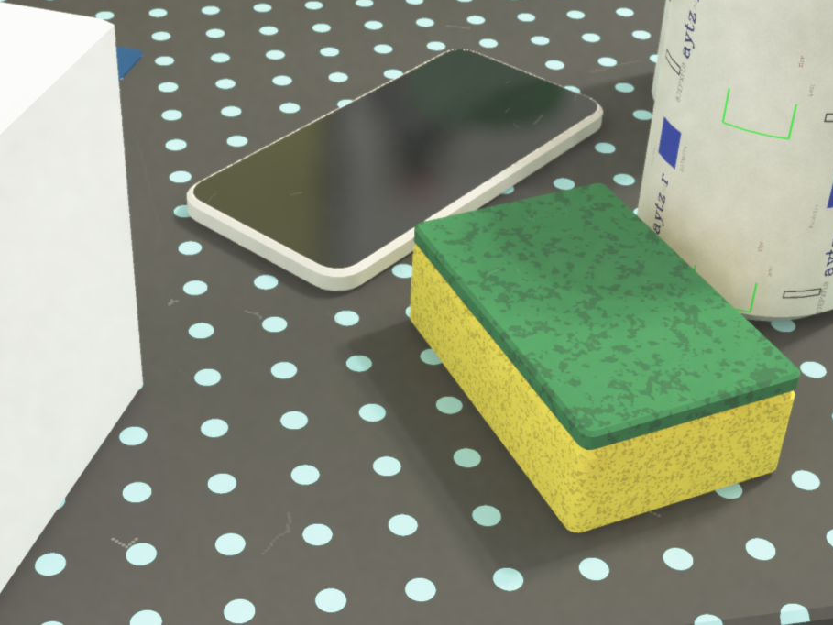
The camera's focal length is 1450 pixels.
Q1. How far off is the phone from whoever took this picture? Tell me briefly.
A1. Estimated at 47.9 centimeters.

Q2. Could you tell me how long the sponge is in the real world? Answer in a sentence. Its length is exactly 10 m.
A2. Roughly 10 centimeters. The 10 m figure must have the wrong number or unit.

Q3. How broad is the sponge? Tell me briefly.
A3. 6.9 centimeters, roughly.

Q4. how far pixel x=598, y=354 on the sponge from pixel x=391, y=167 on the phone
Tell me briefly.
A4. Around 14.1 centimeters.

